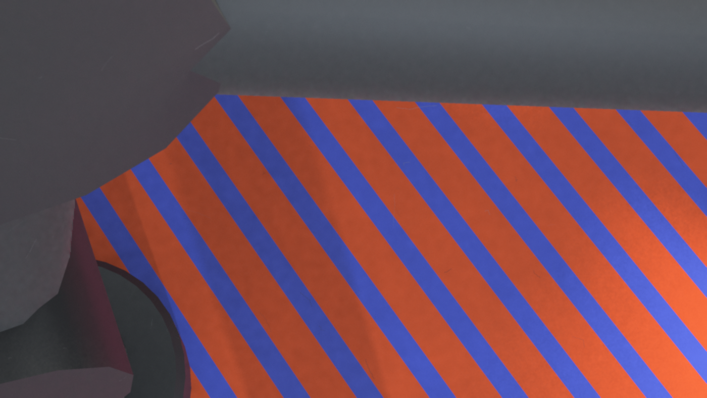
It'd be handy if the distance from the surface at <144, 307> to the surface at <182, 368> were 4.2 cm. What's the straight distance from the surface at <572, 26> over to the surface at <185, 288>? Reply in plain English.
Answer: Straight line: 40.8 cm.
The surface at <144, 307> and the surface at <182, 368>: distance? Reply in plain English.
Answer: It's about 3.6 cm.
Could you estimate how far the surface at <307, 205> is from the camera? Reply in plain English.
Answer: About 60.7 cm from the camera.
